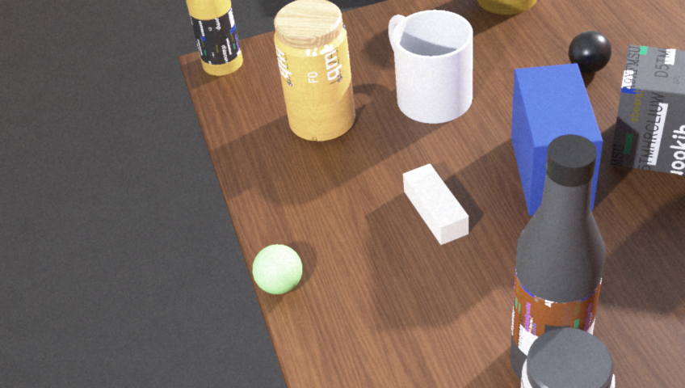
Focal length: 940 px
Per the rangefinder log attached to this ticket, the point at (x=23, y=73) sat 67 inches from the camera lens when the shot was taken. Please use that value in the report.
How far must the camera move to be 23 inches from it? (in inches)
44 inches.
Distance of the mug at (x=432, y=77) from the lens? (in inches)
28.7 inches.
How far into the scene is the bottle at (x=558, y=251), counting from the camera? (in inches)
19.6 inches.
